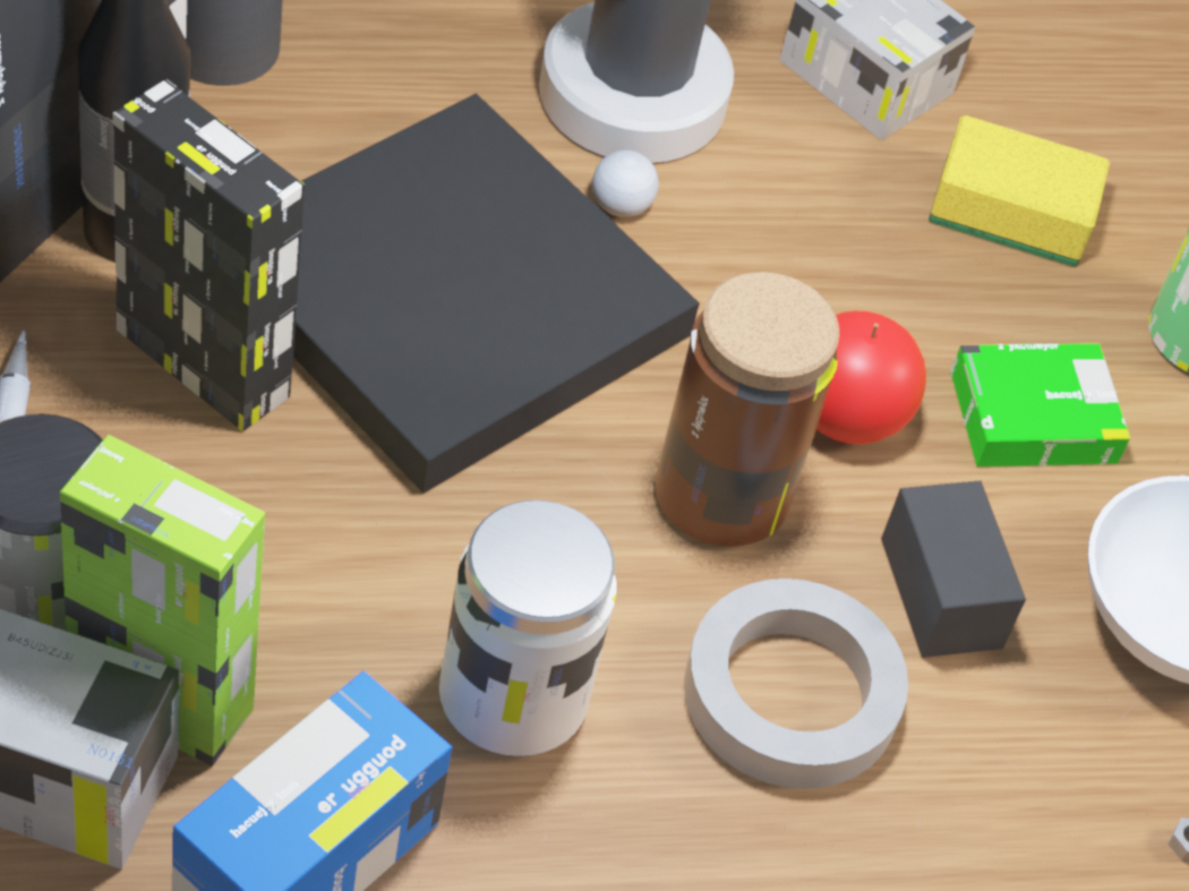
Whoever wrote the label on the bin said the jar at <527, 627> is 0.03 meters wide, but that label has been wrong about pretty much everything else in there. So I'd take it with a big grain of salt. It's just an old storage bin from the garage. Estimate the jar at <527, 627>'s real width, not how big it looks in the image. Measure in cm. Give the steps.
Depth ≈ 123.3 cm
Edge pixels: (452, 609), (602, 646)
Size in the image = √((602 − 452)² + (646 − 609)²) = 154 px
Focal length ≈ 2550 px
Actual size = depth × size in the image ÷ focal length = 123.3 × 154 ÷ 2550 = 7.4 cm
